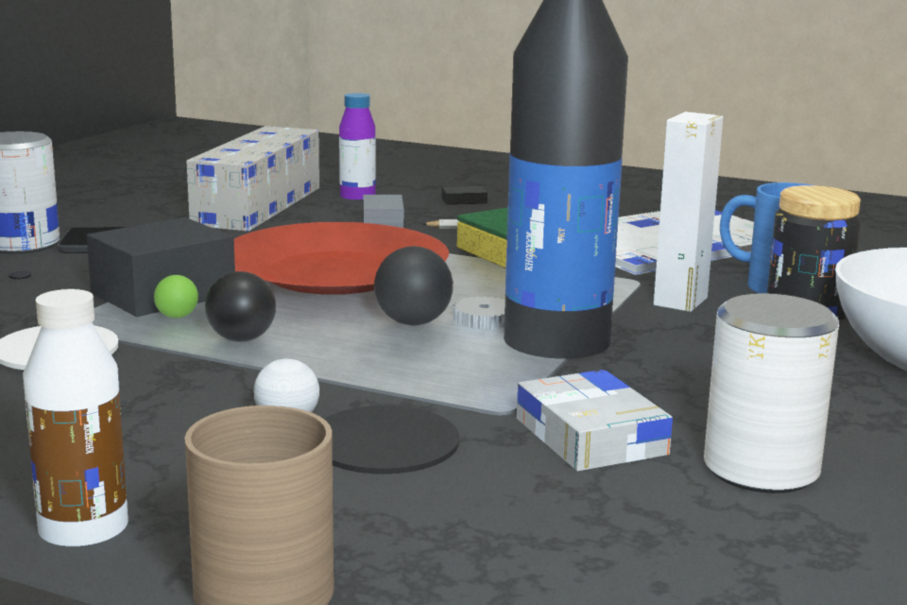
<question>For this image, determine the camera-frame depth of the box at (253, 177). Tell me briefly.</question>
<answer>The depth is 134.4 cm.</answer>
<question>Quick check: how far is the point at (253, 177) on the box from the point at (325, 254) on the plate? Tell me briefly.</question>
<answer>It comes to 15.7 cm.</answer>
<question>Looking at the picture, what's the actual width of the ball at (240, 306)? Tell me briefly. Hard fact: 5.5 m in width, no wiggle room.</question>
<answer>That 5.5 m doesn't fit this picture. I'd estimate 5.5 cm.</answer>
